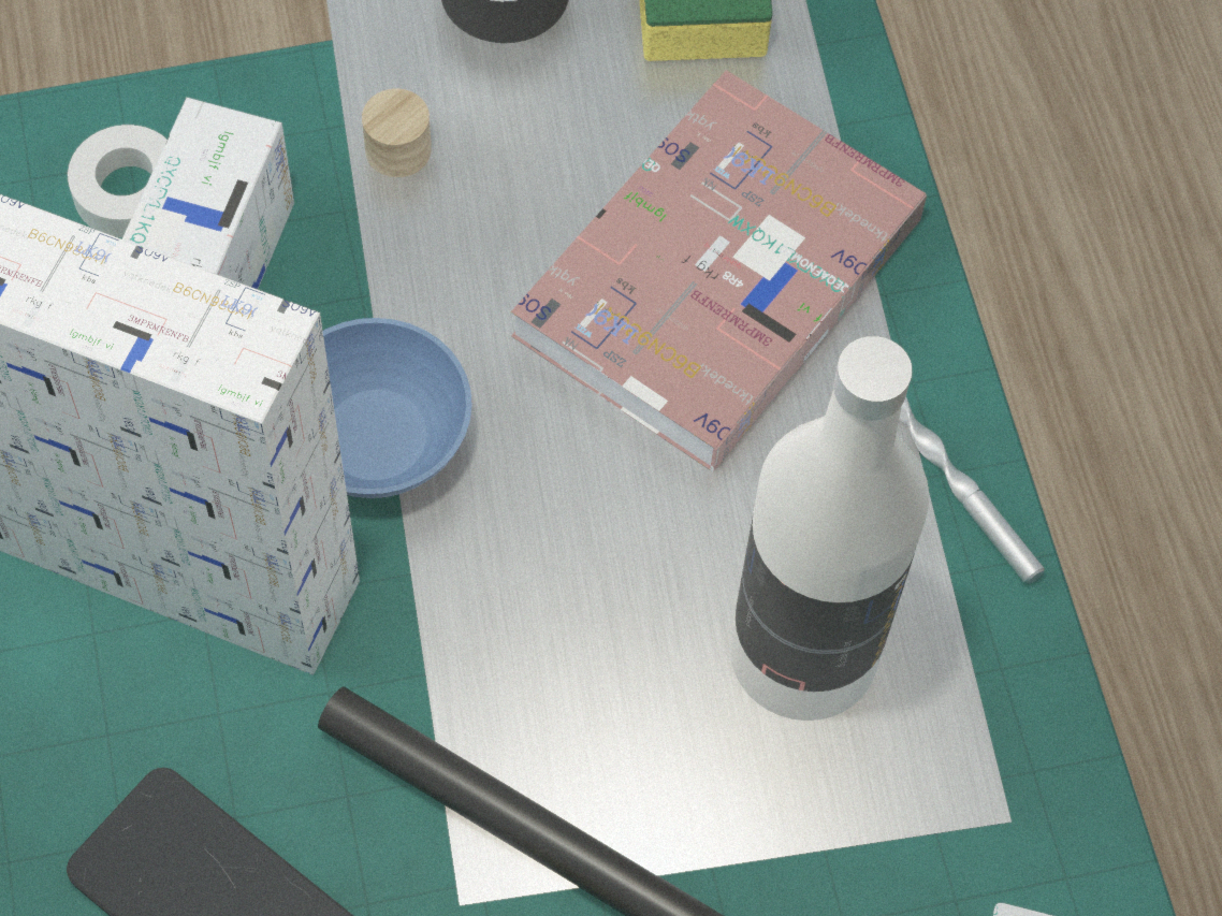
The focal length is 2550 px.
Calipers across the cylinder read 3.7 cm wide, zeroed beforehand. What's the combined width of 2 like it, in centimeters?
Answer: 7.4 cm
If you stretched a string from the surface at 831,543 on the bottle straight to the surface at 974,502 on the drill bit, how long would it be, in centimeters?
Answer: about 23.7 cm
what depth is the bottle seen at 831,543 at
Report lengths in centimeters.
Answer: about 110.5 cm
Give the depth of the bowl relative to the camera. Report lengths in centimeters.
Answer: about 135.3 cm
